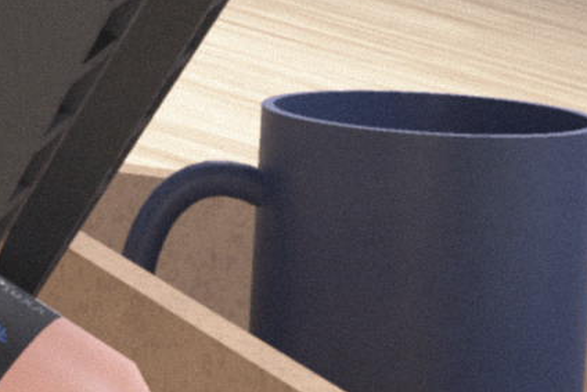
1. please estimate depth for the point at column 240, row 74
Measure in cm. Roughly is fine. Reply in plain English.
That's 198 centimetres.
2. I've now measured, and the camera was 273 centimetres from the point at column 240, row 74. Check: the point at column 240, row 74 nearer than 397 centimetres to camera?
yes
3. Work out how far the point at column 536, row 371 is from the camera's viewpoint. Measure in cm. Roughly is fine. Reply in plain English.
That's 98 centimetres.
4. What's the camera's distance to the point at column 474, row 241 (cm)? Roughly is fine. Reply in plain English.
That's 96 centimetres.
